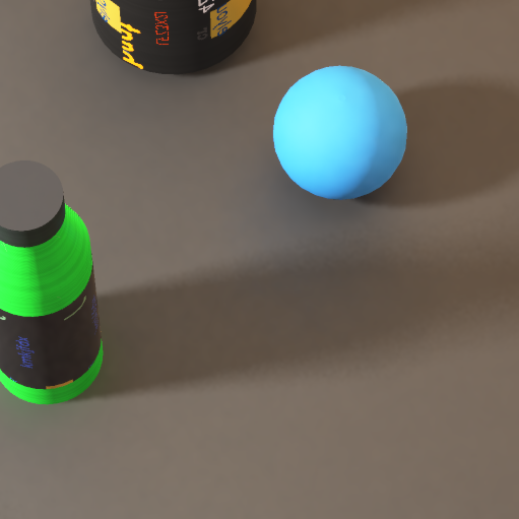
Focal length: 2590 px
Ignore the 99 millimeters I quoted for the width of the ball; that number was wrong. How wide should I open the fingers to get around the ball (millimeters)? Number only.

56

